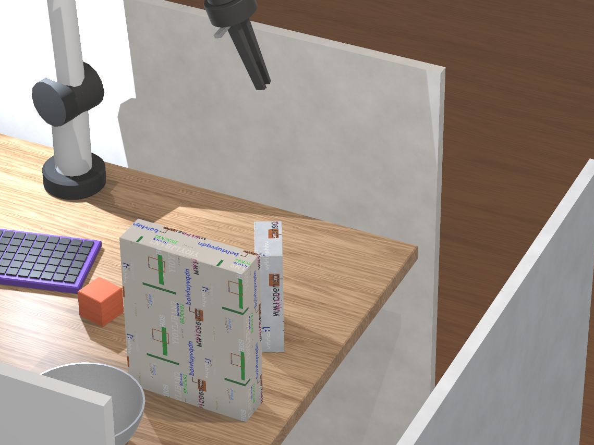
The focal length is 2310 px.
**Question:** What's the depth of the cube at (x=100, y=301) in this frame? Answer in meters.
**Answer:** about 3.51 m

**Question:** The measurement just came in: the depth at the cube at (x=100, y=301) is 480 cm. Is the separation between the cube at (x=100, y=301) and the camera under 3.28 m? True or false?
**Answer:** false

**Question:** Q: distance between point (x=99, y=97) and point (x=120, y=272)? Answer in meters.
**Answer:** about 0.42 m

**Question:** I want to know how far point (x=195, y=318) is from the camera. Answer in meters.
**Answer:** about 4.49 m

